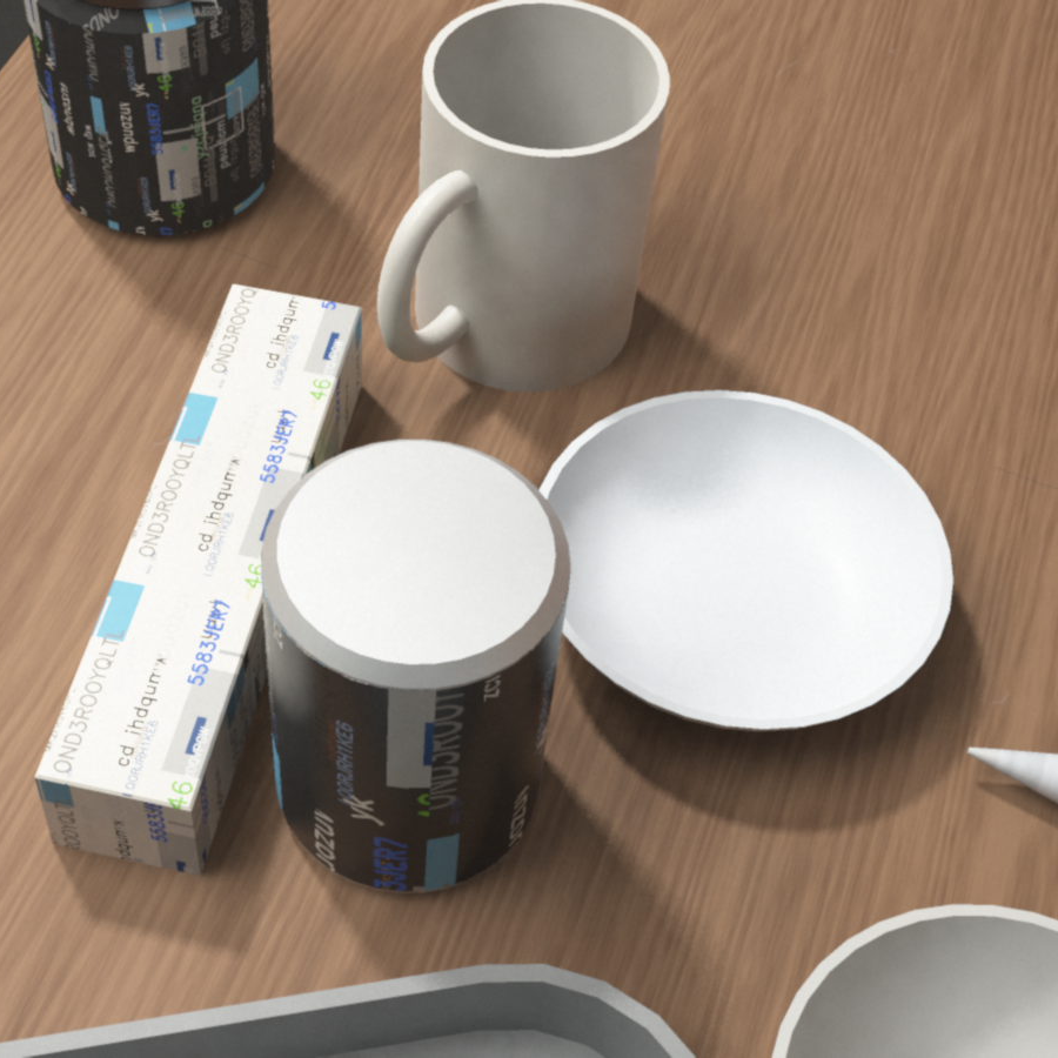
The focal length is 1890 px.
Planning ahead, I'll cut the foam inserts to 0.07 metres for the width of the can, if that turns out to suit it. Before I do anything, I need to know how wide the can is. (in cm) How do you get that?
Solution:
Depth ≈ 45.7 cm
Endpoints: (268, 666), (556, 666)
Apparent size = 556 - 268 = 288 px
Real size = depth * apparent size / focal length = 45.7 * 288 / 1890 = 7.0 cm
